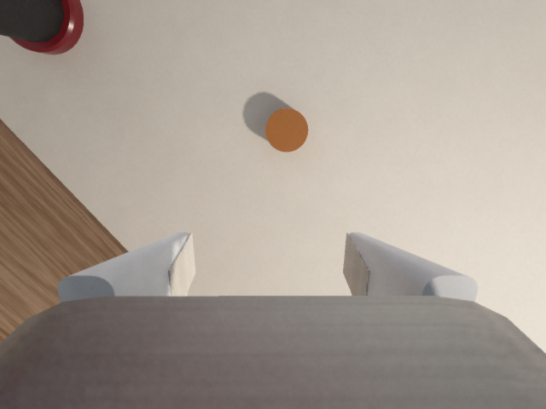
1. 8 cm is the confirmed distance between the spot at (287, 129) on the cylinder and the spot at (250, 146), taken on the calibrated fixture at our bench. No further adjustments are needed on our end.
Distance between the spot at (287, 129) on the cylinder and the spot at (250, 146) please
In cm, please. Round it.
8 cm.
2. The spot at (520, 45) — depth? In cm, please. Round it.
Approximately 47 cm.
